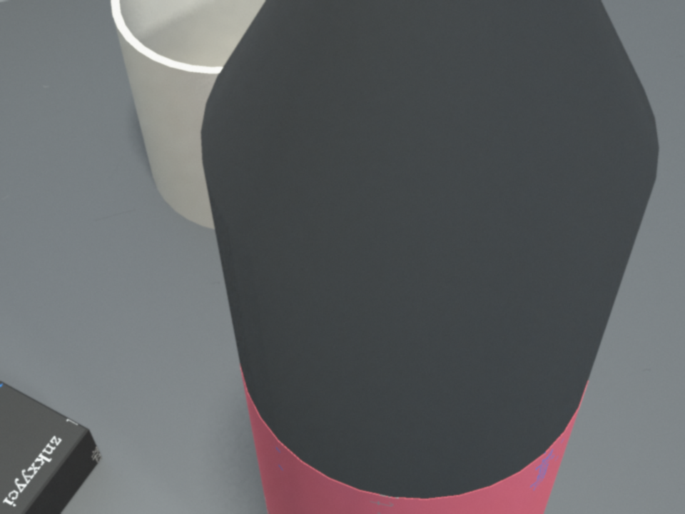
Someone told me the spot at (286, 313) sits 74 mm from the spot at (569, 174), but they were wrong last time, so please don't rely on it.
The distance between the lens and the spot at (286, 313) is 204 mm.
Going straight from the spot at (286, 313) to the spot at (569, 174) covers 58 mm.
